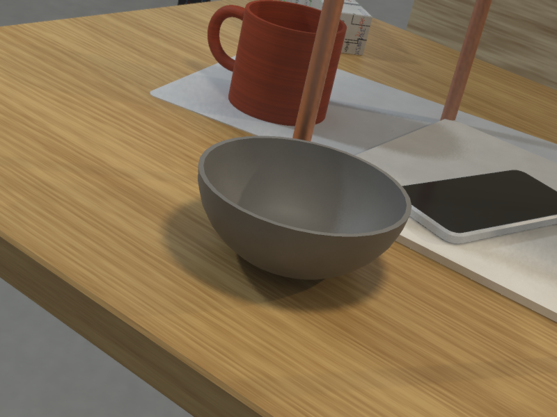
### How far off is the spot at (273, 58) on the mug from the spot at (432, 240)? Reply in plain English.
The distance is about 20.6 centimeters.

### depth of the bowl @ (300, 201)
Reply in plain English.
Around 60.9 centimeters.

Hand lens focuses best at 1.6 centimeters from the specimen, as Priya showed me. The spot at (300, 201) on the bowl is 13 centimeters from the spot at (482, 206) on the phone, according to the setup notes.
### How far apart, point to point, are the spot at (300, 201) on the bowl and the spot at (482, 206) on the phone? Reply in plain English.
That's given as 13 centimeters.

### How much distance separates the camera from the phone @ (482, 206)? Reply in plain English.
Depth: 63.2 centimeters.

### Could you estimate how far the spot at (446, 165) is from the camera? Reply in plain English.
That's 70.3 centimeters.

